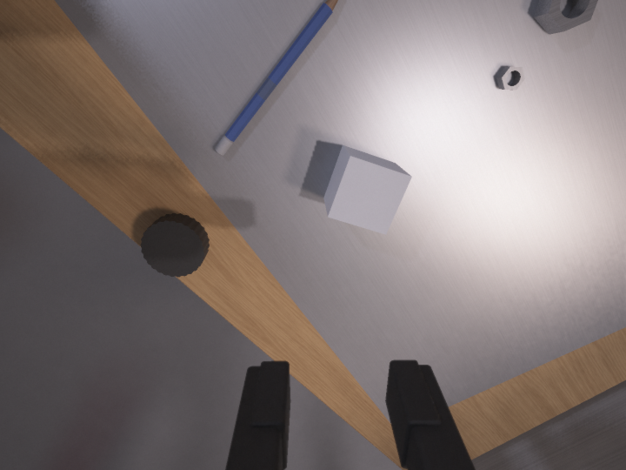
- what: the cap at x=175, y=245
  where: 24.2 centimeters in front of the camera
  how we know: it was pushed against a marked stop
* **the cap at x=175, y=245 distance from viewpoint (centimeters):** 24.2
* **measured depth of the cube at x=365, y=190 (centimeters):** 20.5
